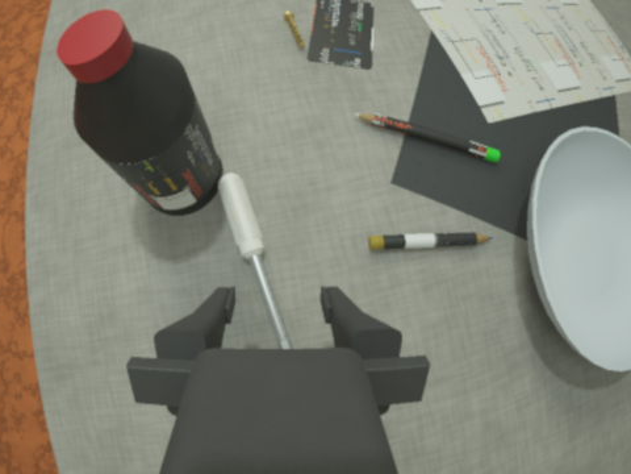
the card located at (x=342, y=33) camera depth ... 299 mm.
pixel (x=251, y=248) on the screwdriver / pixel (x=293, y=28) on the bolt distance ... 193 mm.
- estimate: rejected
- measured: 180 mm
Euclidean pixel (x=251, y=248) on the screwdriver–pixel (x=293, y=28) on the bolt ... 180 mm.
